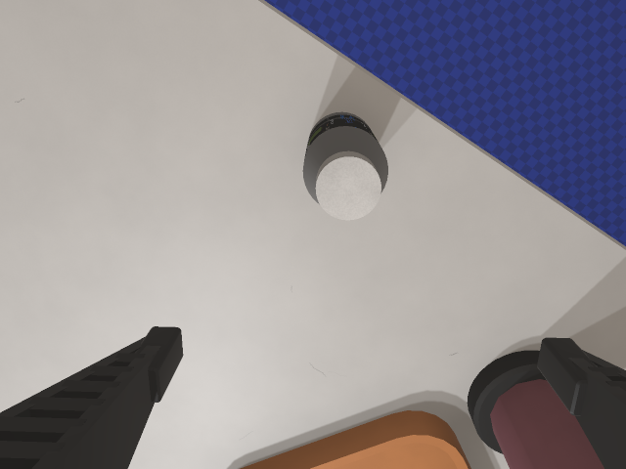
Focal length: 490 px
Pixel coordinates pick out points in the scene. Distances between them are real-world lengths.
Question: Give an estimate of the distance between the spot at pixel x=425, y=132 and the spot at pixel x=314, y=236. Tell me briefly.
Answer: They're about 10.5 cm apart.

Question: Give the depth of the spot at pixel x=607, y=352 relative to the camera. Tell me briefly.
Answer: About 37.7 cm from the camera.

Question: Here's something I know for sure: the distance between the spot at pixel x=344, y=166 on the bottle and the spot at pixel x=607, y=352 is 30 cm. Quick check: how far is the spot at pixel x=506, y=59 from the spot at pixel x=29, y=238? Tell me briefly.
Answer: It comes to 102.7 cm.

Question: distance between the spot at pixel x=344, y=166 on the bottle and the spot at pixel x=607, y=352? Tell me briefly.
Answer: It comes to 30 cm.

